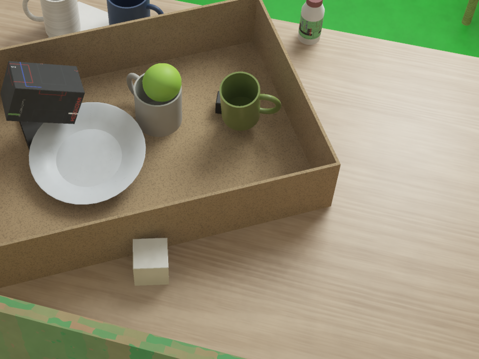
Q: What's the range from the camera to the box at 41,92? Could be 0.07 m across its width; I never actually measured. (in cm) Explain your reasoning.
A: True size ≈ 9.9 cm
Endpoints: (40, 122), (44, 64)
Apparent size = √((44 - 40)² + (122 - 64)²) = 58 px
Focal length ≈ 900 px
Depth = focal length × true size / apparent size = 900 × 9.9 / 58 = 153.6 cm
